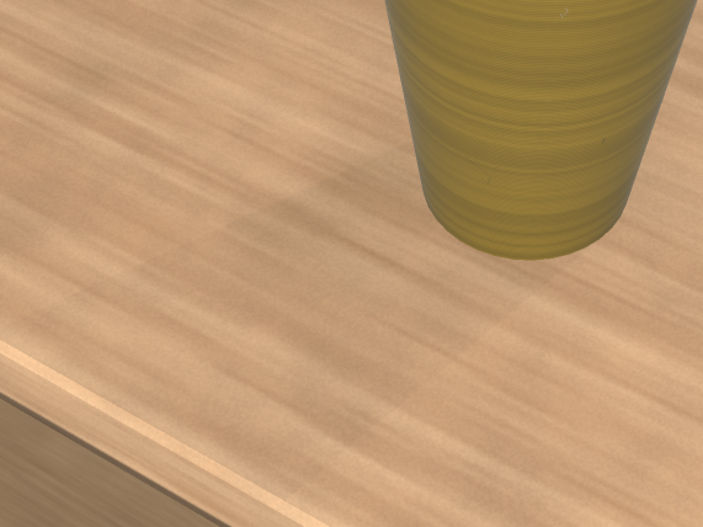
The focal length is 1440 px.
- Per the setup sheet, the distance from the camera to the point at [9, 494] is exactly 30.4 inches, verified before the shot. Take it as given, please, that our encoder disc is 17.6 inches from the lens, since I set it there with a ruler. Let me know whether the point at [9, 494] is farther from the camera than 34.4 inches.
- no
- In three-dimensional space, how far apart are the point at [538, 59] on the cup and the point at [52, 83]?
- 4.8 inches
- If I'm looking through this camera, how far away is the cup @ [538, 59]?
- 8.5 inches
